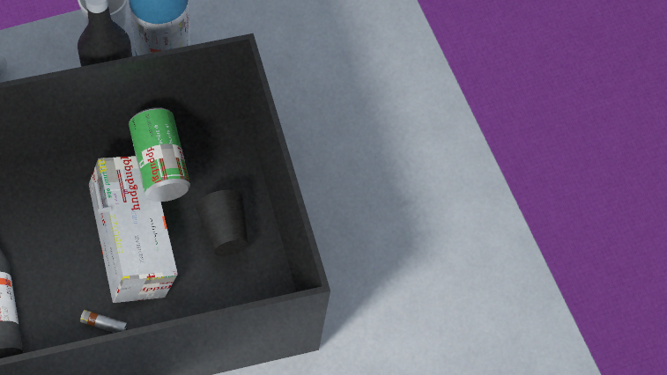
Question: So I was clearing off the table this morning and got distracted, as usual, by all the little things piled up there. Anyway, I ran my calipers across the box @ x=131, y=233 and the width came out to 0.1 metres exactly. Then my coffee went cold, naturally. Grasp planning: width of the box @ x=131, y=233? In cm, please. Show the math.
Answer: Physical size = 10.0 cm (as stated)
So the width is 10.0 cm.
